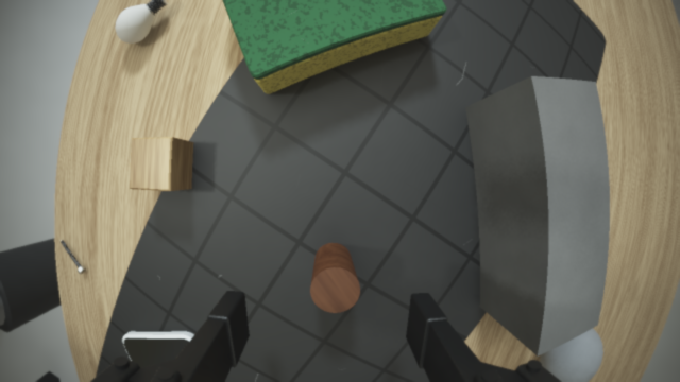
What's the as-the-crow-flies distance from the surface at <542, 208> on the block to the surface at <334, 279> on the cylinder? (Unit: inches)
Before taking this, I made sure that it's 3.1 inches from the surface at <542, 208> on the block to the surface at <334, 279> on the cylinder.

3.1 inches, going by the figure you gave.

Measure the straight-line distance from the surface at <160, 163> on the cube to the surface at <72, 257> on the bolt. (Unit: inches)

4.2 inches

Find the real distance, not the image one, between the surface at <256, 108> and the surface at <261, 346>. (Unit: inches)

It comes to 4.8 inches.

